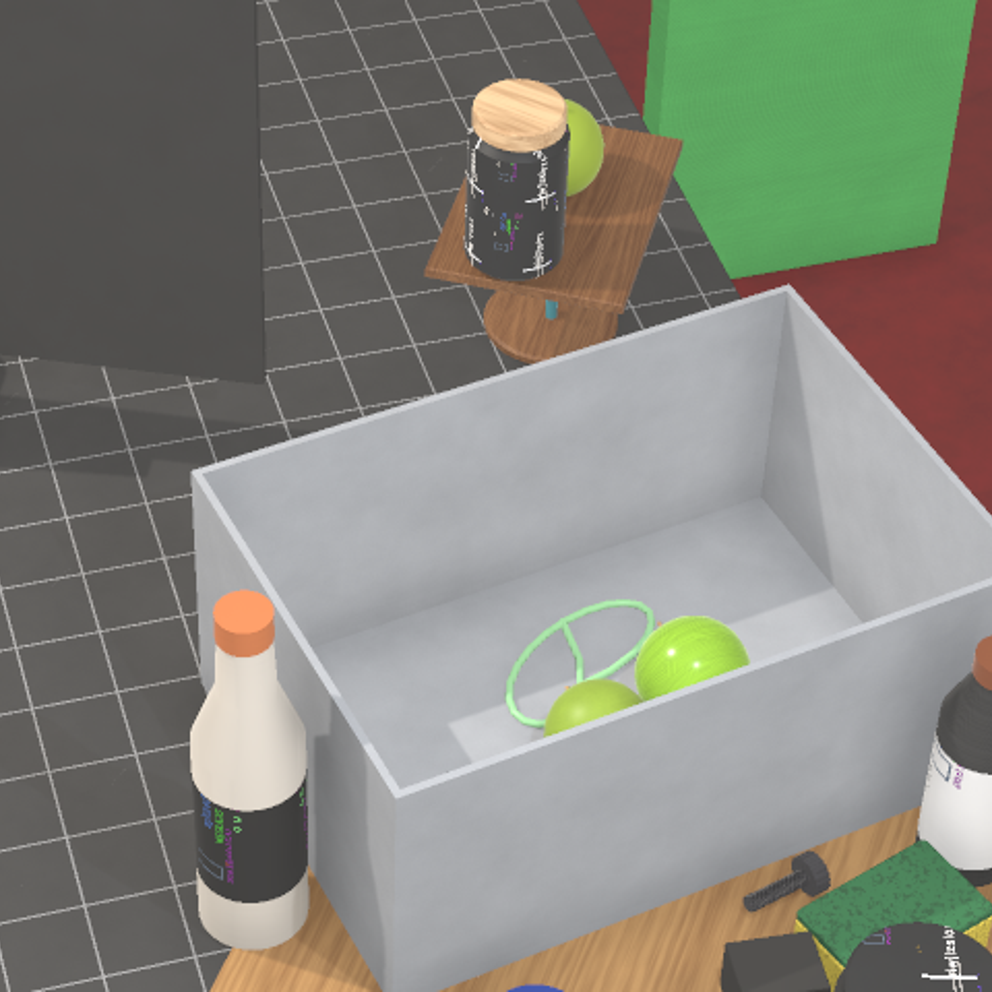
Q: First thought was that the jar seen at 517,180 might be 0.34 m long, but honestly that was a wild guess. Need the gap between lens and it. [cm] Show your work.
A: Physical size: about 12.4 cm
Edge pixels: (513, 280), (520, 80)
Size in the image = sqrt((520 - 513)^2 + (280 - 80)^2) = 200 px
Focal length: about 3150 px
Distance = focal length * physical size / size in the image = 3150 * 12.4 / 200 = 195.3 cm
